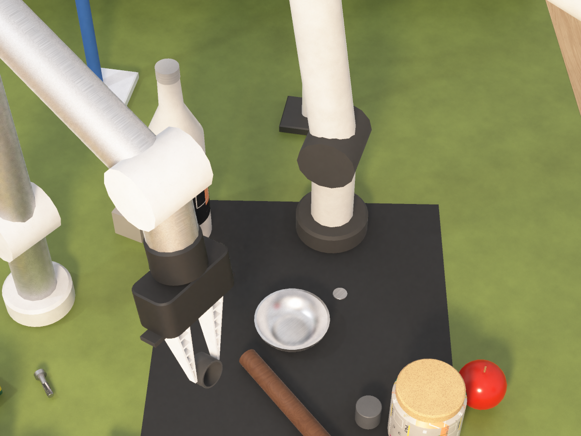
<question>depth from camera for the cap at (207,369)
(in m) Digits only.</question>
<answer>1.2</answer>
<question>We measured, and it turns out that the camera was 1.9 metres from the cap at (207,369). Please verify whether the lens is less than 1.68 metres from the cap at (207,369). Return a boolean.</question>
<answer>False</answer>
